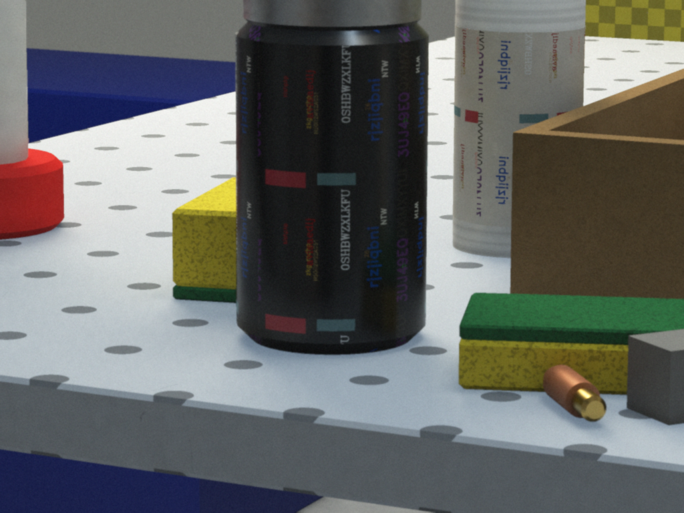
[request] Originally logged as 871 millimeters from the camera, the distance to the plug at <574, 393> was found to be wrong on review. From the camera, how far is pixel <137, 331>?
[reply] 1092 millimeters
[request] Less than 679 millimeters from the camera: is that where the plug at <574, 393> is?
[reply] no
